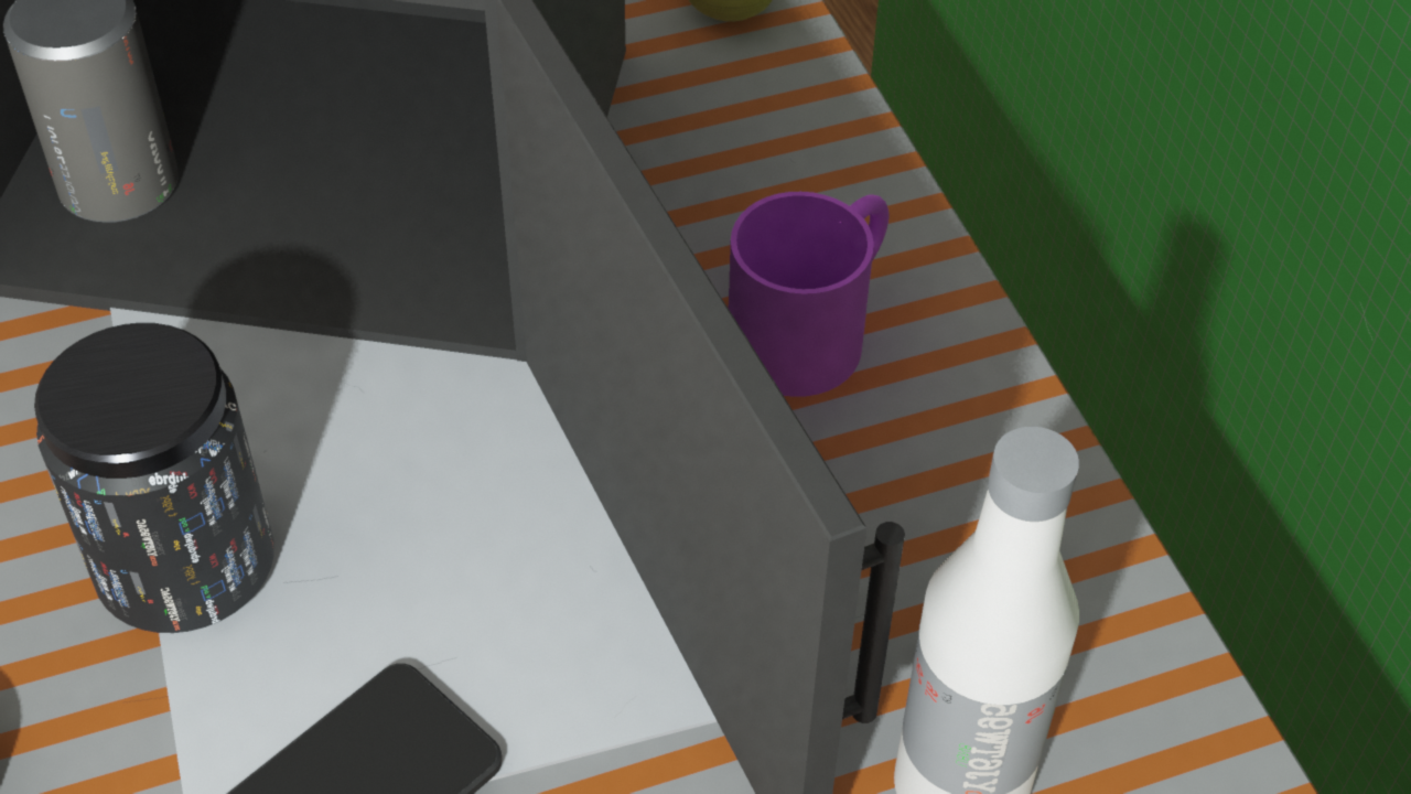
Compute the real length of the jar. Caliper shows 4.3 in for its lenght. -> 4.3 in
